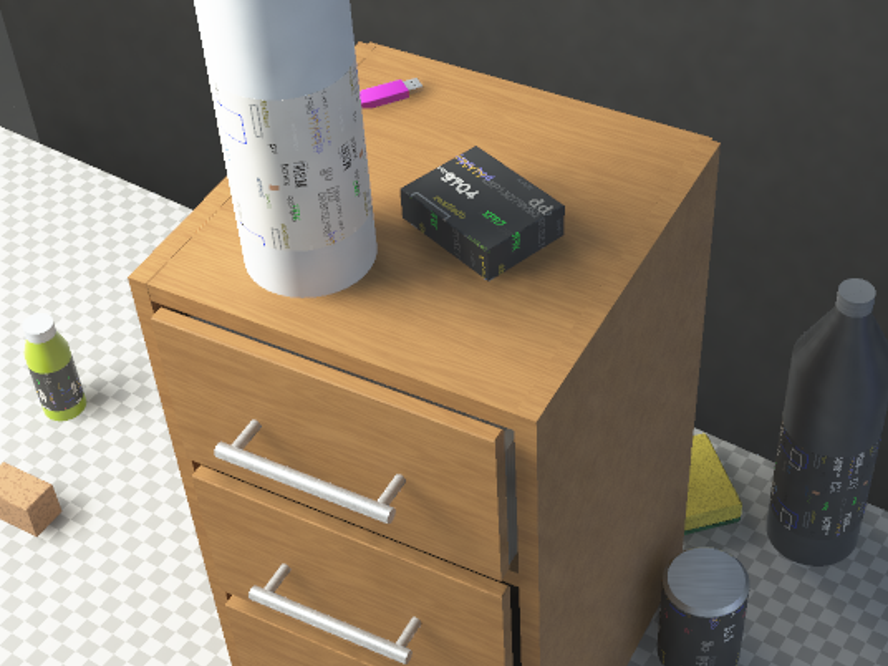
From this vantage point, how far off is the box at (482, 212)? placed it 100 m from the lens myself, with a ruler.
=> It looks closer to 103 centimeters, so I'd double-check that 100 m.
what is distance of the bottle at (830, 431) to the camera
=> 133.9 centimeters
